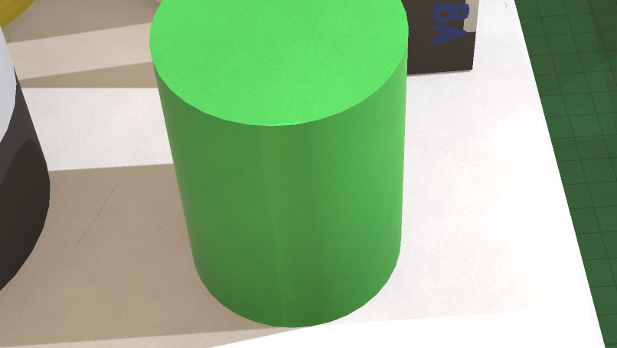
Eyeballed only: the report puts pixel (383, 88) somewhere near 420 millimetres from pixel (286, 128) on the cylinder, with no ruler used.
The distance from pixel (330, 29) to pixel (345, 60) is 10 millimetres.
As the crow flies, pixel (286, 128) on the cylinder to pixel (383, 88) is 22 millimetres.
